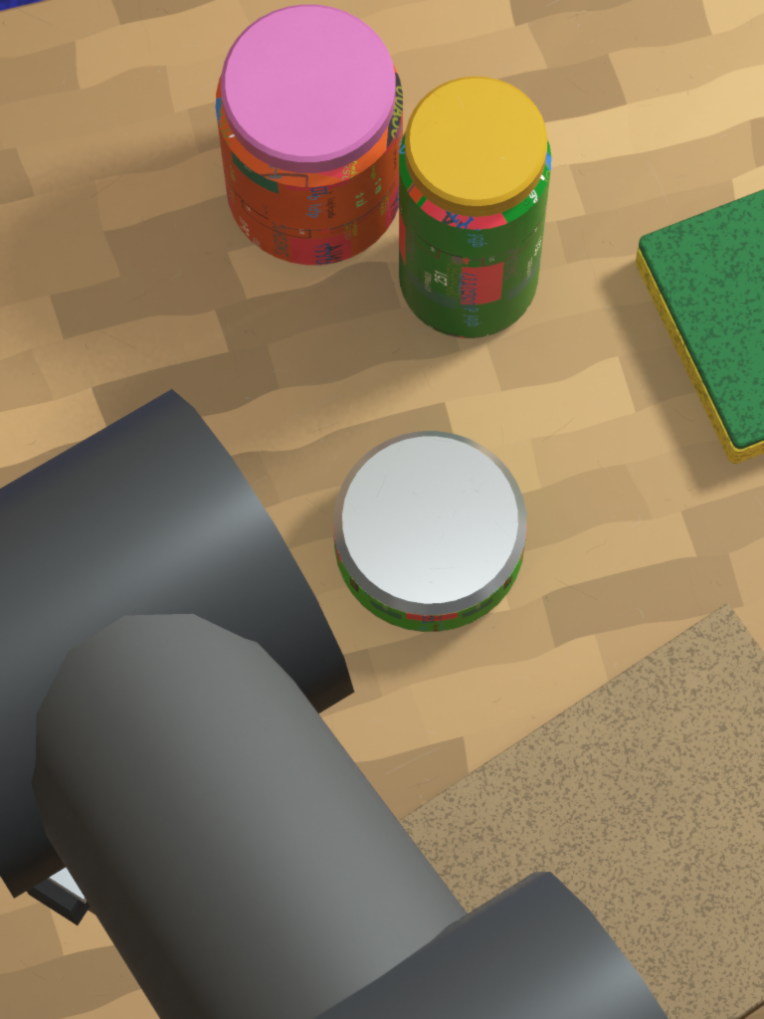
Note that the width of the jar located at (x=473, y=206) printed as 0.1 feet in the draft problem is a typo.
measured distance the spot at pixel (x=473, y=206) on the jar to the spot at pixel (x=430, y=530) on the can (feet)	0.5
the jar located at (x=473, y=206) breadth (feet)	0.2
